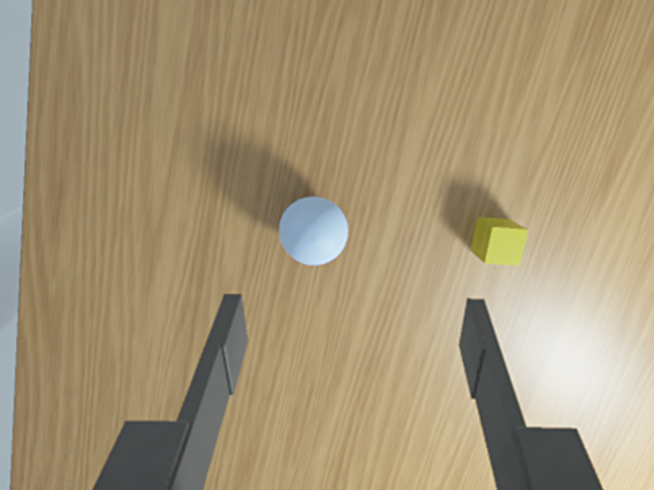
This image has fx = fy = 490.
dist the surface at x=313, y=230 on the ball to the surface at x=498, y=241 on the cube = 11.8cm
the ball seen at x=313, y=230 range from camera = 26.8cm
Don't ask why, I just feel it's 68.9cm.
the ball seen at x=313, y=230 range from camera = 26.8cm
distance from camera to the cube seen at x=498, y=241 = 29.8cm
